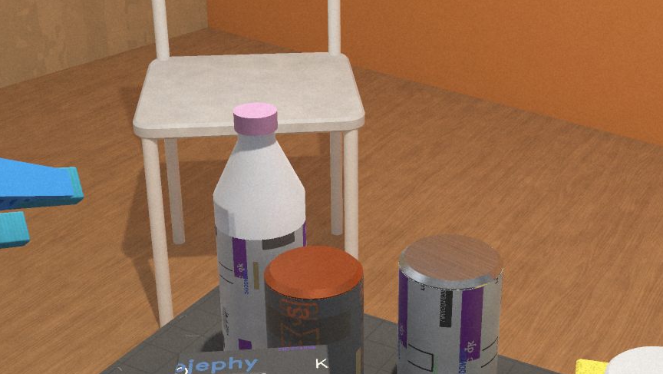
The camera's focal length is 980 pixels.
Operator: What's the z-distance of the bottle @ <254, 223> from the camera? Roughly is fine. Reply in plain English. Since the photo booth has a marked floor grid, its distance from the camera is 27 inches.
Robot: 27 inches.
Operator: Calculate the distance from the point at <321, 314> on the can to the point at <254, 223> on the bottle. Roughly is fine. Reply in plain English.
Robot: It comes to 3 inches.
